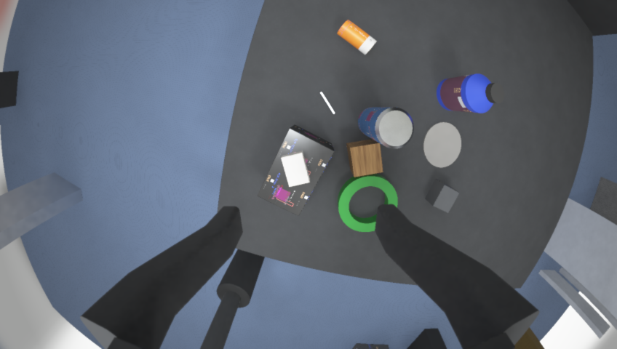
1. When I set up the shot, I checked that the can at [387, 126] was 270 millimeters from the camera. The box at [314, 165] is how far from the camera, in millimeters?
345
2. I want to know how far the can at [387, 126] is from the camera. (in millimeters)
270
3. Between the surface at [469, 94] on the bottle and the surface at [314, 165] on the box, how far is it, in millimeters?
266
